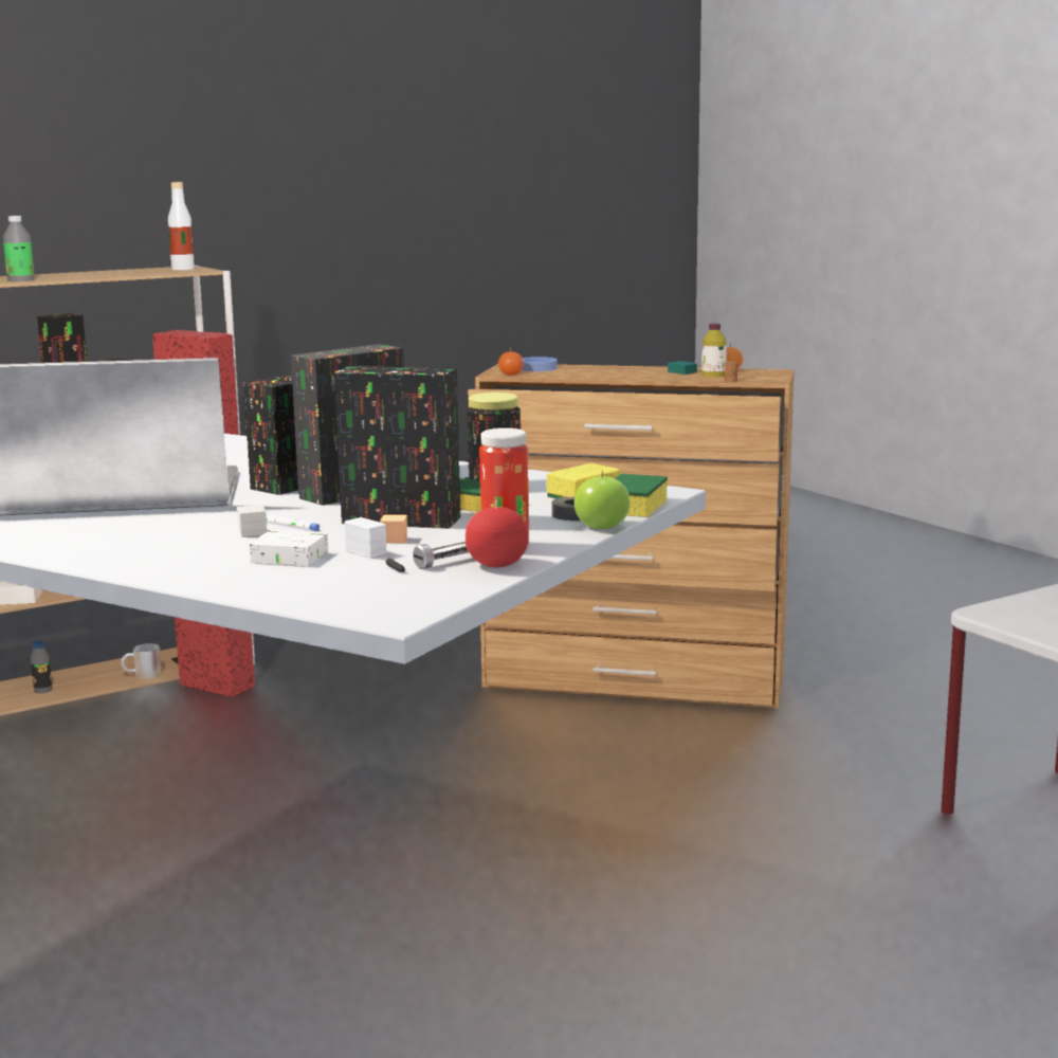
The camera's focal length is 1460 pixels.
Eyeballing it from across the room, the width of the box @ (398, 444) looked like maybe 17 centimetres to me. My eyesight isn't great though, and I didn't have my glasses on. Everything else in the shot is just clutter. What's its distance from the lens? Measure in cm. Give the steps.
Physical span ≈ 16.6 cm
Edges: (338, 449), (459, 446)
Apparent span = √((459 - 338)² + (449 - 446)²) = 121 px
Distance from the camera = focal length · physical span / apparent span = 1460 · 16.6 / 121 = 200.3 cm
